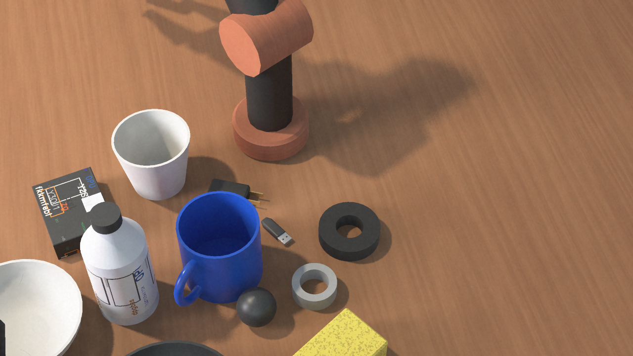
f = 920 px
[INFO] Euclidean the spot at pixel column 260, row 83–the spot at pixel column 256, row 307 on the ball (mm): 262
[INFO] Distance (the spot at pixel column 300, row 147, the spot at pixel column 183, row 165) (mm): 155
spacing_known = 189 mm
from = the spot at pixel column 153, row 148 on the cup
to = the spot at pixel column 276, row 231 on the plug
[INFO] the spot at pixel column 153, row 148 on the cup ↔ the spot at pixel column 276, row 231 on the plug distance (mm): 189
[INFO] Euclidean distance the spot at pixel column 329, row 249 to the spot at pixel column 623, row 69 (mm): 500
